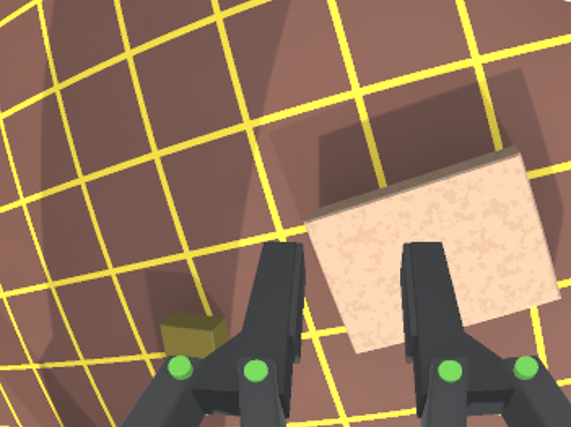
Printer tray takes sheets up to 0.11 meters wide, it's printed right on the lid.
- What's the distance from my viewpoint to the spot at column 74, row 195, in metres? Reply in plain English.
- Depth: 0.248 meters.
